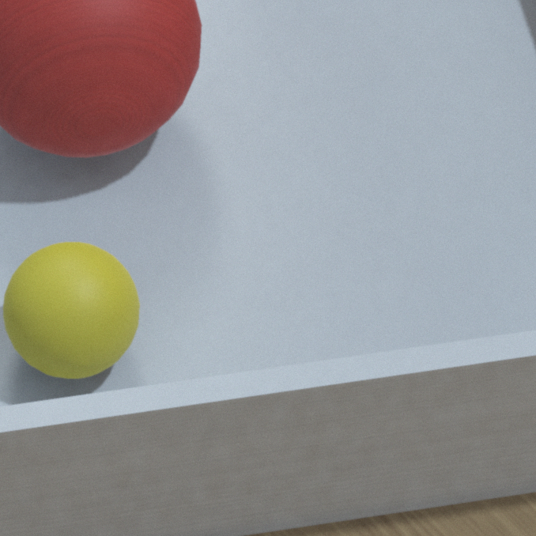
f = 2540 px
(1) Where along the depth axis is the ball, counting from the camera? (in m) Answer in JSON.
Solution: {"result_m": 0.717}
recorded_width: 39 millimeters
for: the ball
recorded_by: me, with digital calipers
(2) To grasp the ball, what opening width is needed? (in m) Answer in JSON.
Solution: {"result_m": 0.039}
